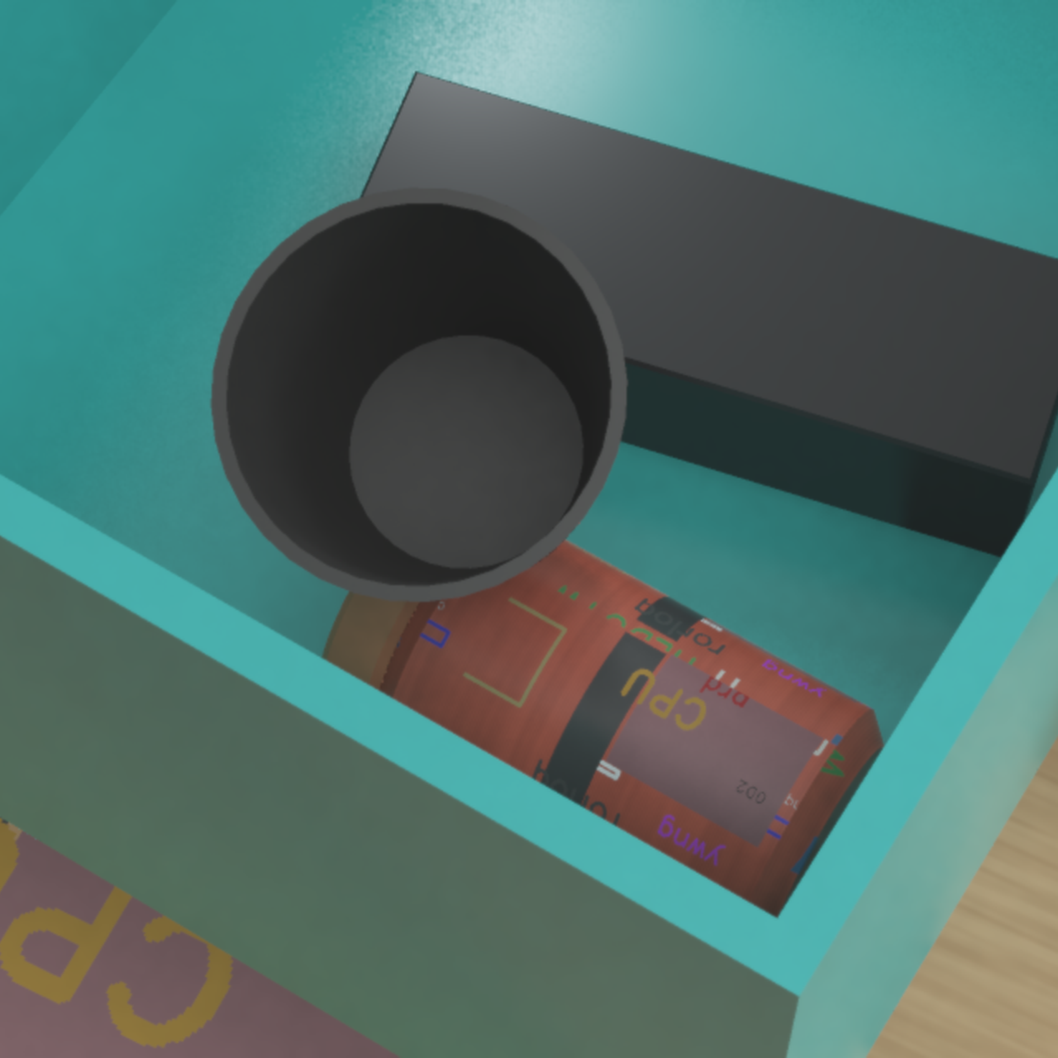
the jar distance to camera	0.72 metres
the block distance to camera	0.79 metres
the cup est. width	0.08 metres
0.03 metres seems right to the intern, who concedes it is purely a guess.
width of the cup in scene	0.08 metres
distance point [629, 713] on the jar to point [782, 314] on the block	0.12 metres
